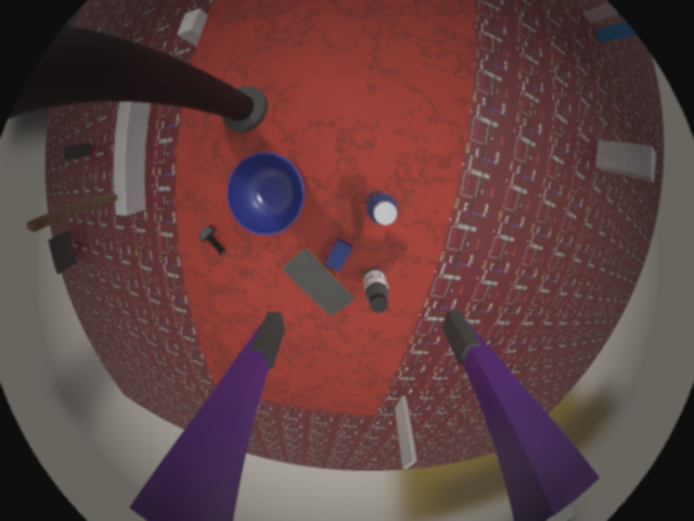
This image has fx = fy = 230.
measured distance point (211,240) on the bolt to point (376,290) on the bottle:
13.2 inches
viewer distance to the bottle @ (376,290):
14.6 inches
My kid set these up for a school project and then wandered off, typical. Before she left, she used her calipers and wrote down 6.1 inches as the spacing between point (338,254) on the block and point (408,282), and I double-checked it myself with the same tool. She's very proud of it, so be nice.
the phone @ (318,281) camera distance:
17.6 inches
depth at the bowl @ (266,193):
15.1 inches
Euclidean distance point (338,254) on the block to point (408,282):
6.1 inches
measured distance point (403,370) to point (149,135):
104.2 inches
